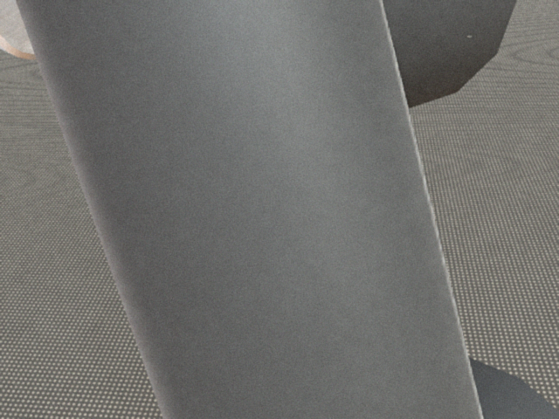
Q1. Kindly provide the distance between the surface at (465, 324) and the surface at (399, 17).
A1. 1.311 m.

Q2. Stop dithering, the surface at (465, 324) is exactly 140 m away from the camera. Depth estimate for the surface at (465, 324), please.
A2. About 1.364 m, going by the photo. Is 140 m a typo?

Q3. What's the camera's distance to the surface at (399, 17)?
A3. 0.155 m.

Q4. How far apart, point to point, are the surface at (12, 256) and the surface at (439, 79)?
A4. 1.7 m.

